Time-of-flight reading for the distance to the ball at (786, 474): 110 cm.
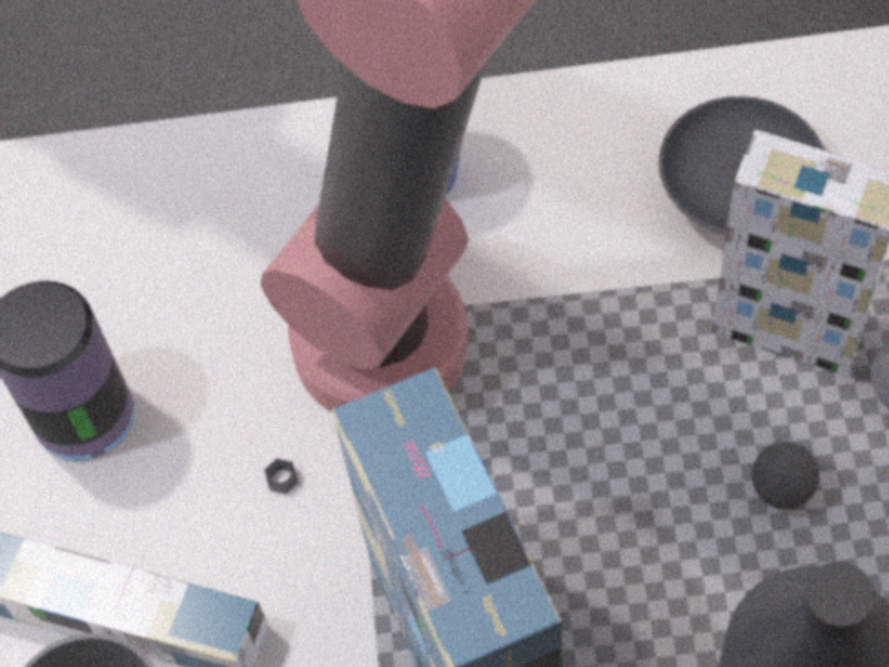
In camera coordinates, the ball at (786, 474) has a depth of 110 cm.
